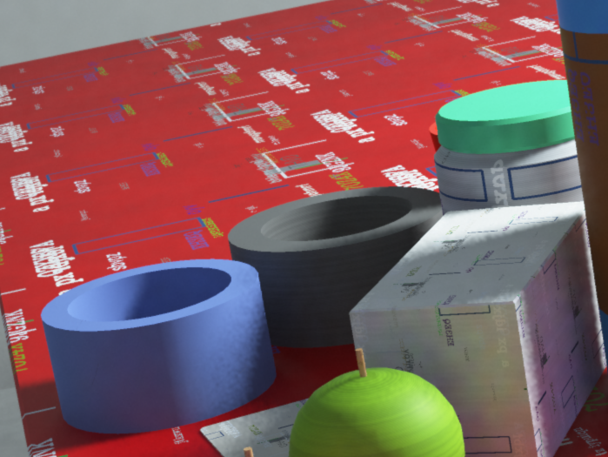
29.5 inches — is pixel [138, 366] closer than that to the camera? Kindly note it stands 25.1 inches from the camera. Yes.
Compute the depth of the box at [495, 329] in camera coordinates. 21.3 inches.
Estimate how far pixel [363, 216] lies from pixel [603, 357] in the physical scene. 6.1 inches.
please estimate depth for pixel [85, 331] 25.2 inches.
